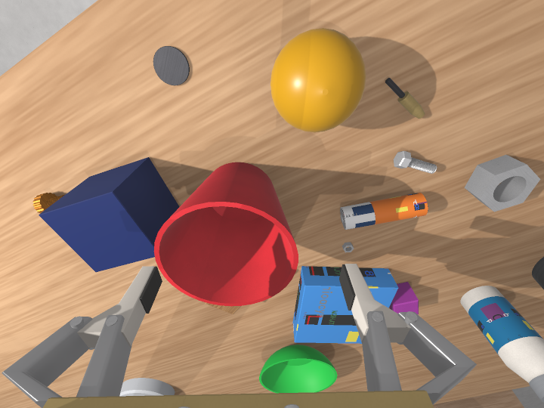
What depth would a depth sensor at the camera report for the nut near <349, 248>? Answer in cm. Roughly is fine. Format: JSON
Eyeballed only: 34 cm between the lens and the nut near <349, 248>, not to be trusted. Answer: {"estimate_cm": 26}
